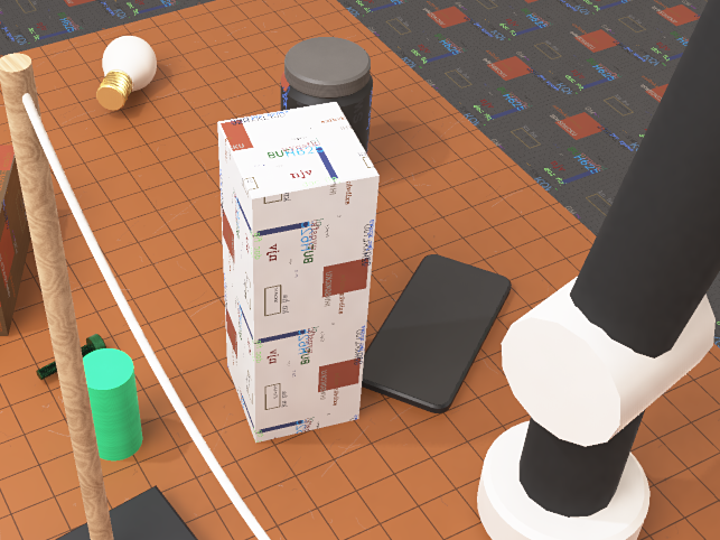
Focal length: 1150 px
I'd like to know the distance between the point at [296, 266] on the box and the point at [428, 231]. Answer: 27.7 cm.
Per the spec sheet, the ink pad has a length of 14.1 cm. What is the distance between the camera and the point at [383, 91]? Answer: 104.9 cm.
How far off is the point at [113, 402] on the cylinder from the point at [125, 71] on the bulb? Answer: 39.7 cm.
